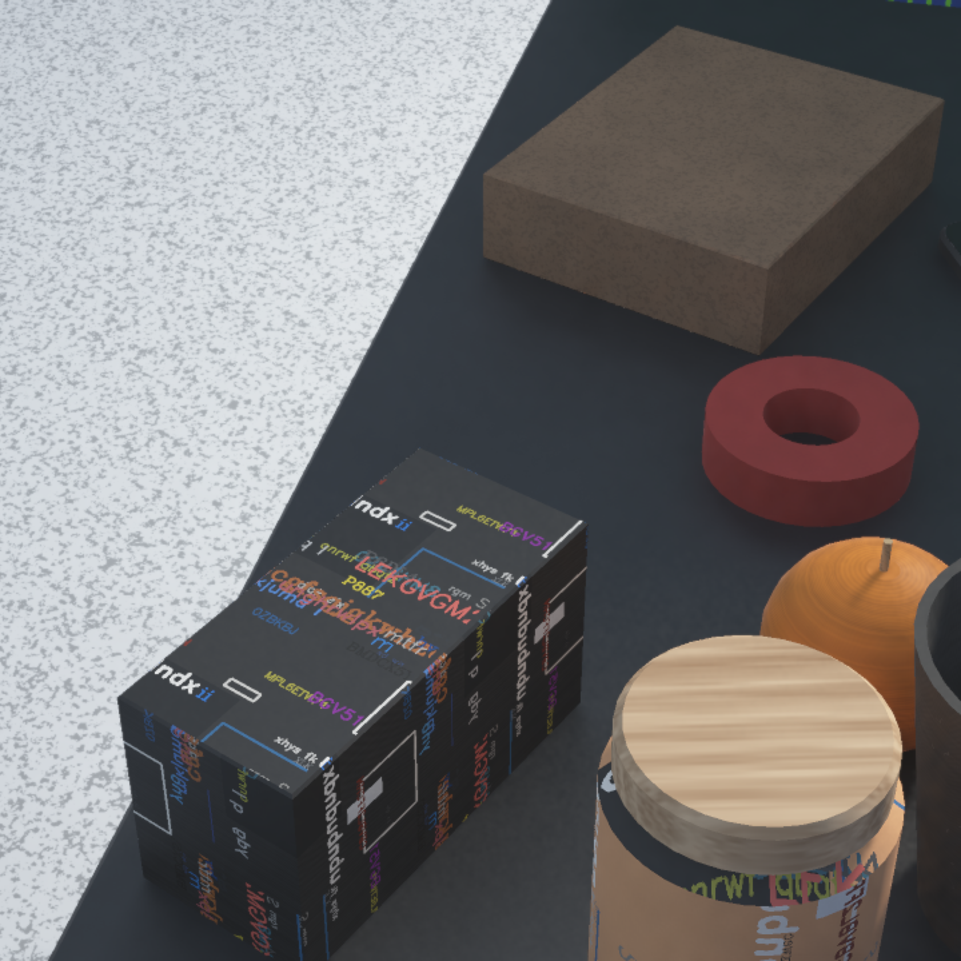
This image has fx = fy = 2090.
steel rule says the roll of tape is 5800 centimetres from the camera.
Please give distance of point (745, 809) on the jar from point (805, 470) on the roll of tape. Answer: They're about 25.5 centimetres apart.
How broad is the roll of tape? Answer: 6.8 centimetres wide.
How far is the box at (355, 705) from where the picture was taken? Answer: The camera is 53 centimetres from the box at (355, 705).
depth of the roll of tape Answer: It looks closer to 67.8 centimetres, so I'd double-check that 5800 centimetres.
